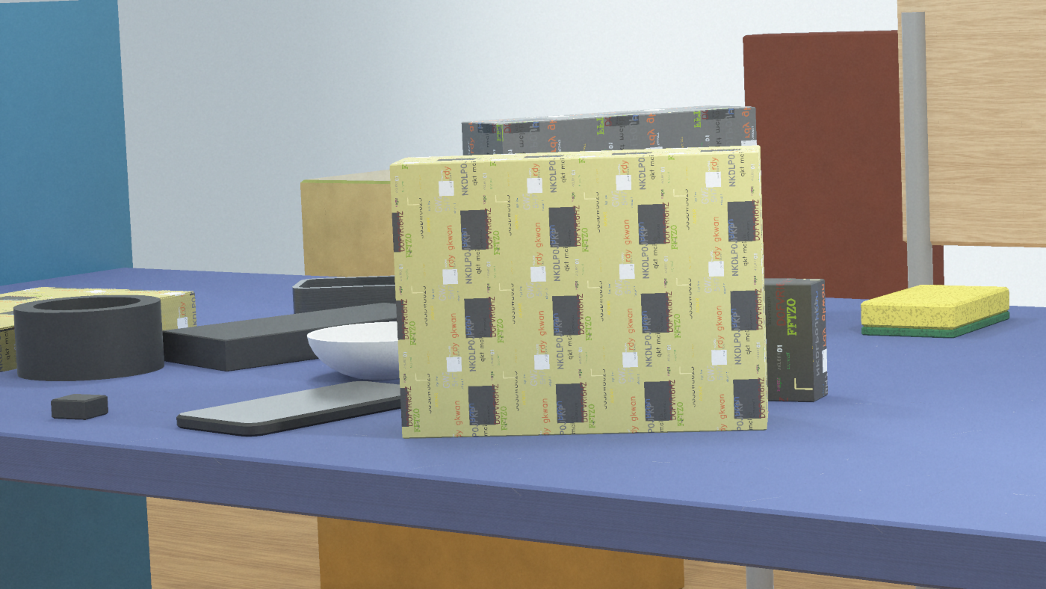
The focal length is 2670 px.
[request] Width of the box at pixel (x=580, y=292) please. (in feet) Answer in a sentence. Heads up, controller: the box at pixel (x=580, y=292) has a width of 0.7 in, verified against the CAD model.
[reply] I think there's been a mix-up: it looks like 0.7 feet, not 0.7 in.
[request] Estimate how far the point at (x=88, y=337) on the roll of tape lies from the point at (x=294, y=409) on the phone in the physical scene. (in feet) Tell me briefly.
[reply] Straight line: 0.9 feet.
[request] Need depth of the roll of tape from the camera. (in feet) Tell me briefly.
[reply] Roughly 6.1 feet from the viewpoint.
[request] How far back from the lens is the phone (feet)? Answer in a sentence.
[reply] That's 5.3 feet.
